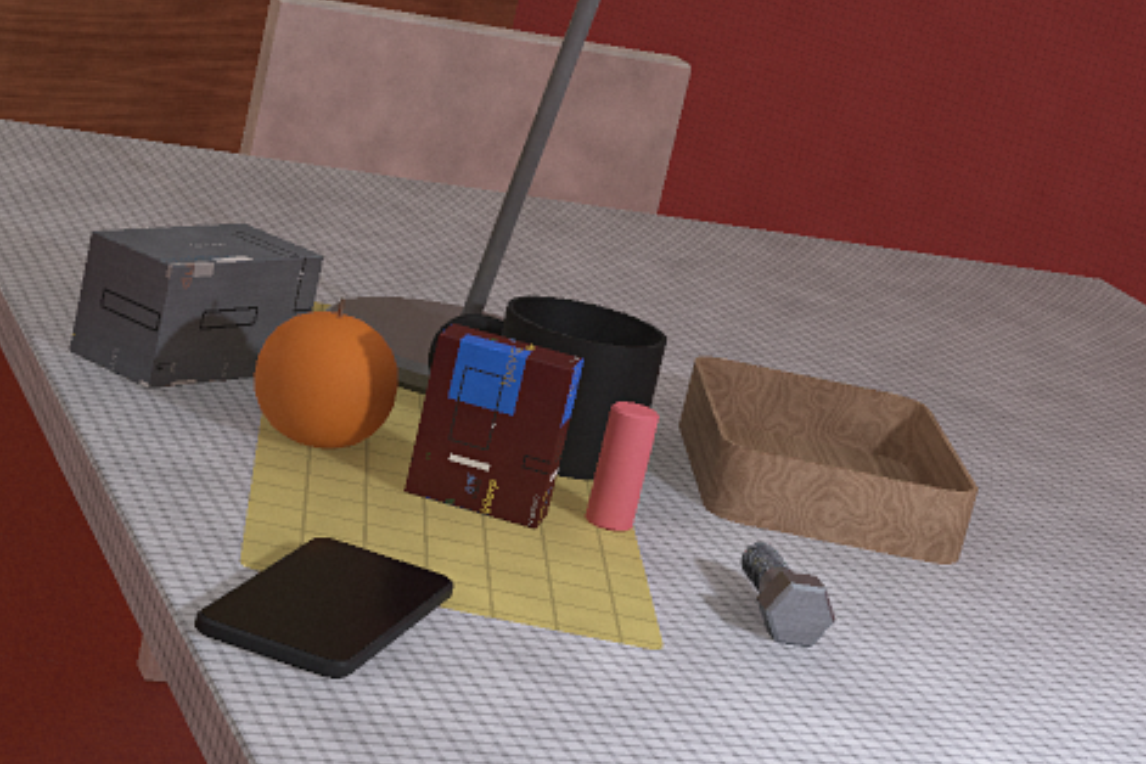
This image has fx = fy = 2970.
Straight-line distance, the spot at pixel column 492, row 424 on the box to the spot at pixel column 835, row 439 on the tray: 0.35 m.
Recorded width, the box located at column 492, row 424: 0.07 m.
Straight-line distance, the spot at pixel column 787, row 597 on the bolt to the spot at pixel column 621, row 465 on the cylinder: 0.14 m.
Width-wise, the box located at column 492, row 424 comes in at 0.07 m.
